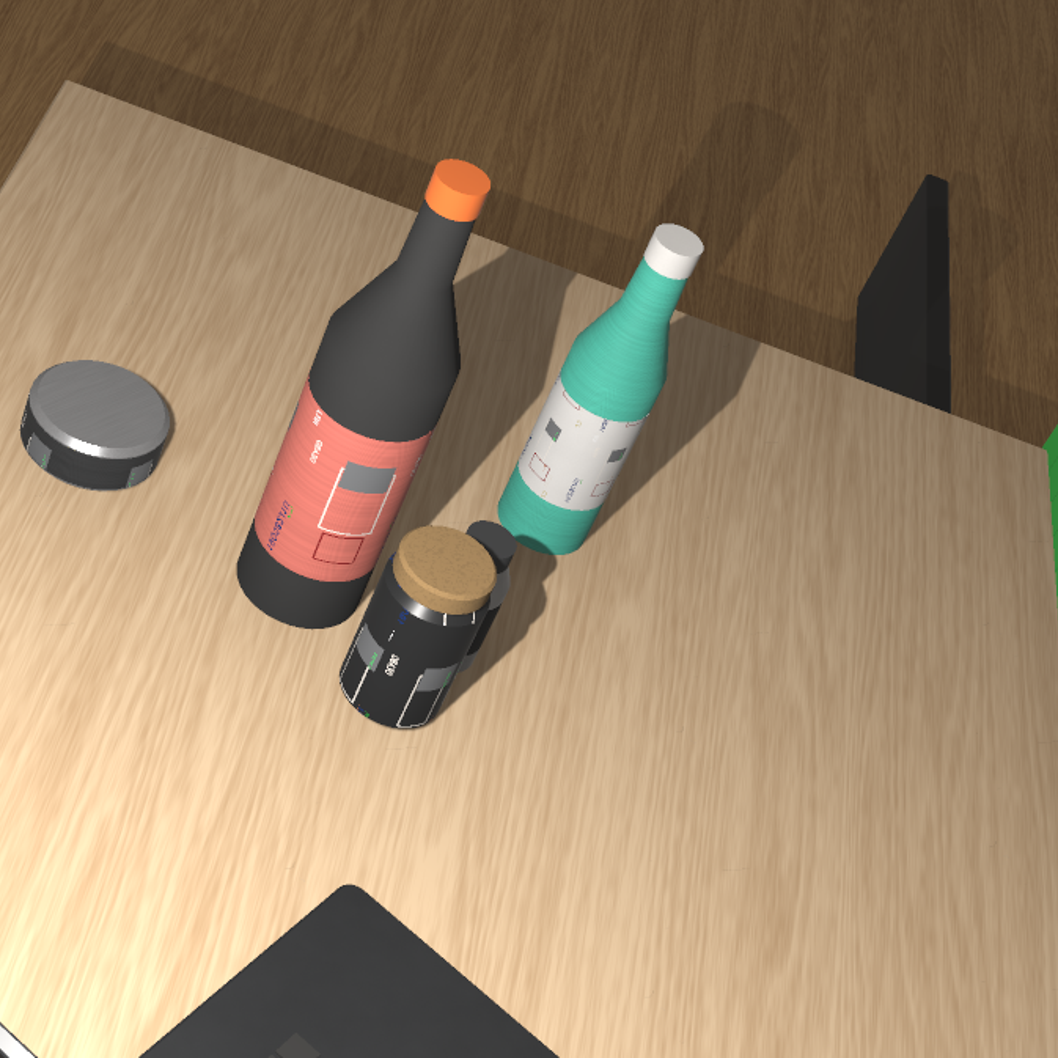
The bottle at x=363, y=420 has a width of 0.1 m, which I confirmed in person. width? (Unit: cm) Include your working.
True size ~ 10.0 cm (given)
No estimate is needed, so the answer is 10.0 cm.
